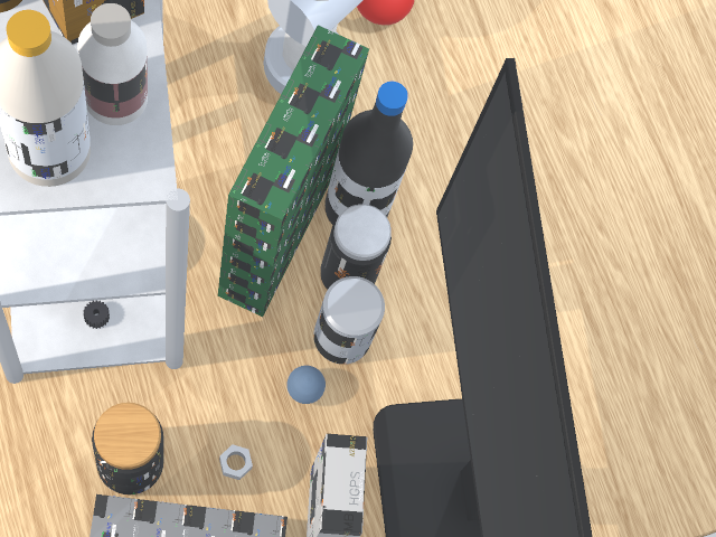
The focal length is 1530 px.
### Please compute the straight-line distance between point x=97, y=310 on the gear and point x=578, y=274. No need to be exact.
22 inches

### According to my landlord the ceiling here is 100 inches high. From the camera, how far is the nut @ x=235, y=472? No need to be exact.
65 inches

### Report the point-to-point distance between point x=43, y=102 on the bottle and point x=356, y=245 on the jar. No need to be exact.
23 inches

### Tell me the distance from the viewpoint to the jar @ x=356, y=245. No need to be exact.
64 inches

